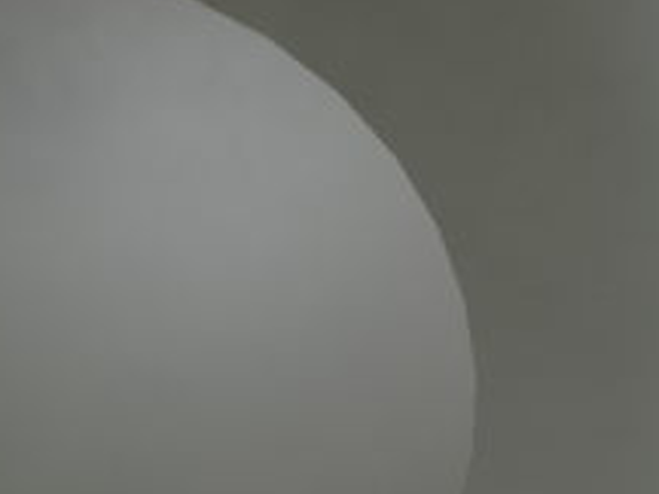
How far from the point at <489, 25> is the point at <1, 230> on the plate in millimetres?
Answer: 67 mm
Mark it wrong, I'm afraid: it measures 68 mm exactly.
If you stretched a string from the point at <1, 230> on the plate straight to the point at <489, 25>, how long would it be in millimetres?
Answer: 68 mm
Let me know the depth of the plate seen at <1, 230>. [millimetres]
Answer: 194 mm
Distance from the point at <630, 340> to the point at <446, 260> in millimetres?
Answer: 26 mm
